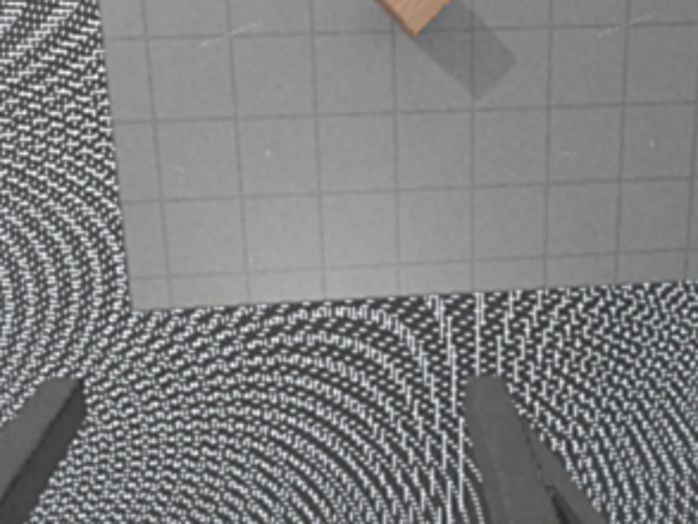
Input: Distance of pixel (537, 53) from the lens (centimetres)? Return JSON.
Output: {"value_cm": 33.6}
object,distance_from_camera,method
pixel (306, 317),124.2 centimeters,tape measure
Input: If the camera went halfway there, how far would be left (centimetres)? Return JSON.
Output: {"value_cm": 62.1}
